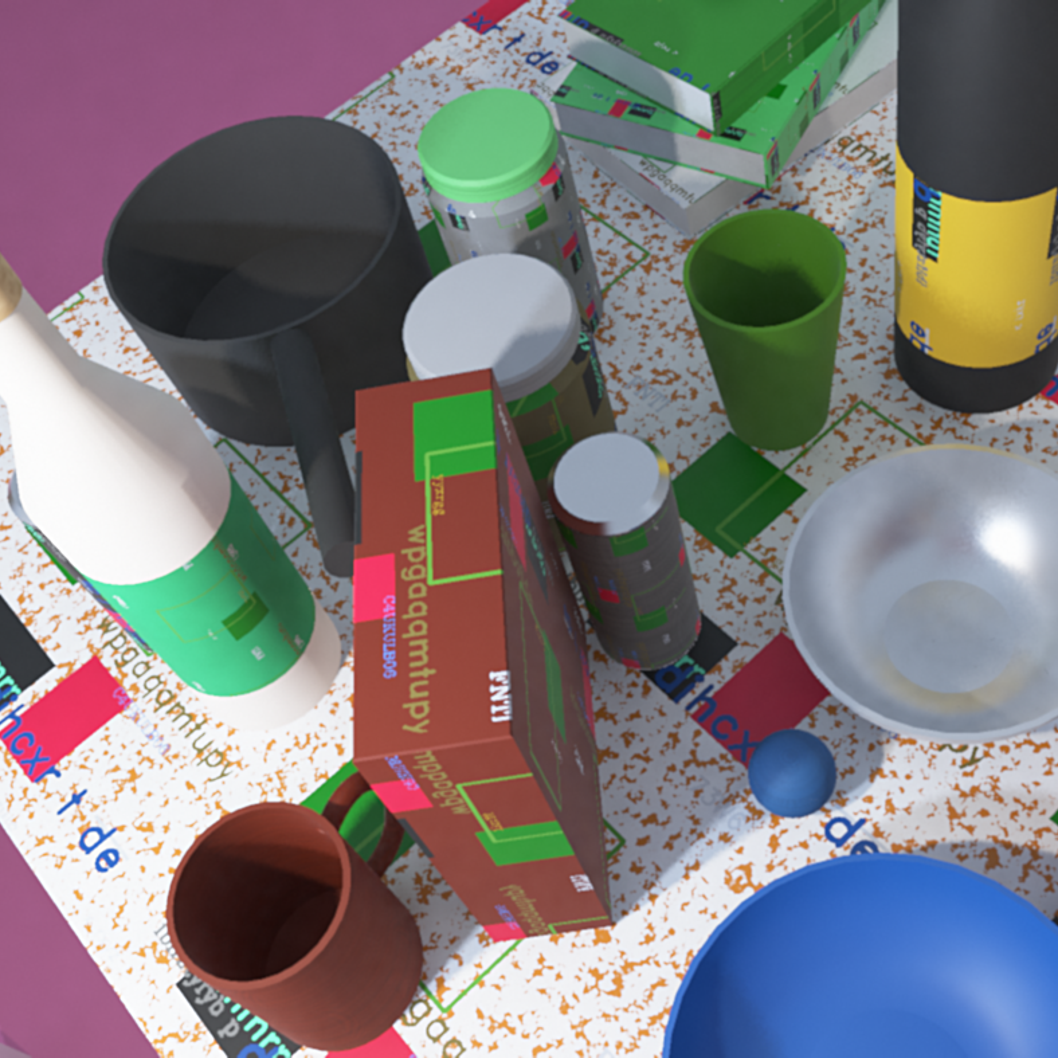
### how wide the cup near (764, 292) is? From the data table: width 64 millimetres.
64 millimetres

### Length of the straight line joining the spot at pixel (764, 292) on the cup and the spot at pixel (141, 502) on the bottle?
313 millimetres

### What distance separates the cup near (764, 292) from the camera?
682 millimetres

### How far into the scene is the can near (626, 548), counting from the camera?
556 millimetres

